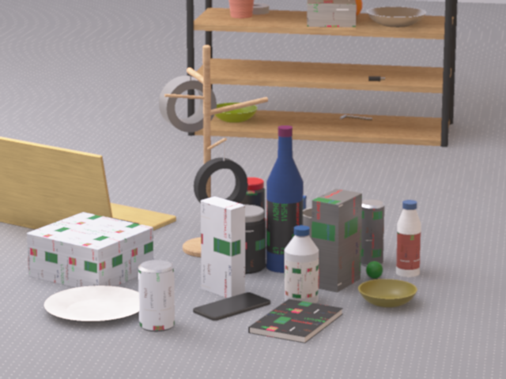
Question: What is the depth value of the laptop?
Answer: 3.68 m

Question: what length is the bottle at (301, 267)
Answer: 0.15 m

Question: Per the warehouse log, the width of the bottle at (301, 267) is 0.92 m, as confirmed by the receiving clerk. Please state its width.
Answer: I think there's been a mix-up: it looks like 0.06 m, not 0.92 m.

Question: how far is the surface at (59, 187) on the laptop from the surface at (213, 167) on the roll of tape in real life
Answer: 0.38 m

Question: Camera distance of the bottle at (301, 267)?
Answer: 3.32 m

